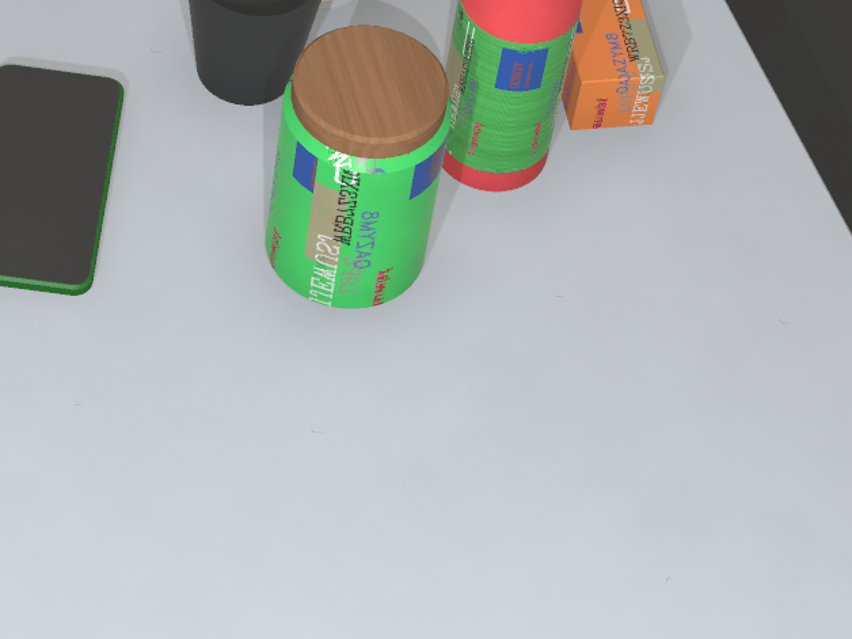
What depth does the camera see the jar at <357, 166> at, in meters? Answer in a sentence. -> It's about 1.65 meters away.
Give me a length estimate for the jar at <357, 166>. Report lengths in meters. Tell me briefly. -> Maybe 0.15 meters.
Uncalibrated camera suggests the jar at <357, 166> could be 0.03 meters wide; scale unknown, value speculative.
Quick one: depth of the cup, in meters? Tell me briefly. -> 1.75 meters from the camera.
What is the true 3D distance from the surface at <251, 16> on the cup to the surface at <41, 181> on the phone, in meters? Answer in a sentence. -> It comes to 0.14 meters.
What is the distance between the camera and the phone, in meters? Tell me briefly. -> About 1.76 meters from the camera.
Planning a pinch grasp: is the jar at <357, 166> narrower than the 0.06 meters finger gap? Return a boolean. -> false
